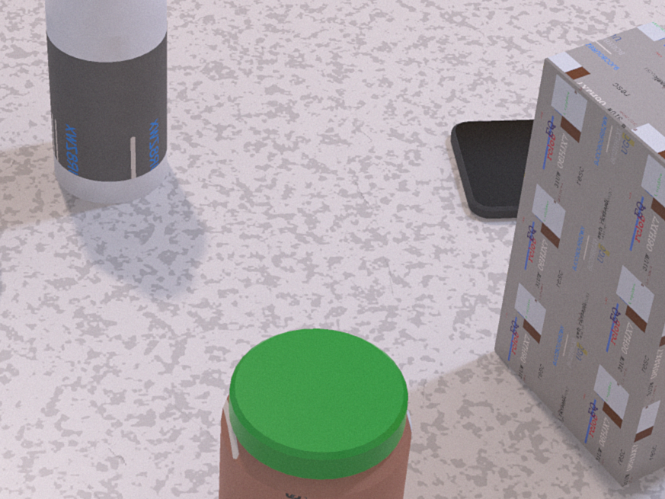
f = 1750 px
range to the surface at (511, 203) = 92.1 centimetres
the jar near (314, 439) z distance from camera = 64.7 centimetres
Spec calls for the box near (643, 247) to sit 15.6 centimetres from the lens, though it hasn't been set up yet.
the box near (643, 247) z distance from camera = 71.6 centimetres
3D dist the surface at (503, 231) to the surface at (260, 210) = 12.7 centimetres
